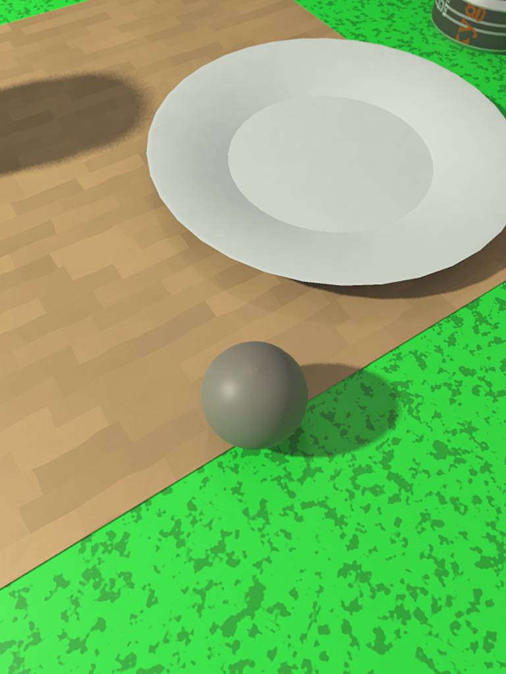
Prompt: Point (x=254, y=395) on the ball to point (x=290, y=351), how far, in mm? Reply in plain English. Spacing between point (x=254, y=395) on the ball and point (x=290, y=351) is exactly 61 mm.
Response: It comes to 61 mm.

